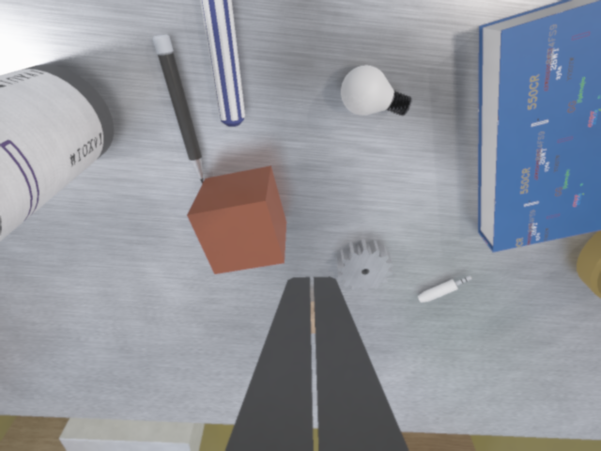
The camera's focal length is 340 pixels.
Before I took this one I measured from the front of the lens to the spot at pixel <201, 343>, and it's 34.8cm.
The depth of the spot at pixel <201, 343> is 34.8cm.
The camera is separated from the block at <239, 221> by 20.6cm.
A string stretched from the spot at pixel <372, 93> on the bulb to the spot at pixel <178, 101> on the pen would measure 11.3cm.
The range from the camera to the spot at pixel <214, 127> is 22.3cm.
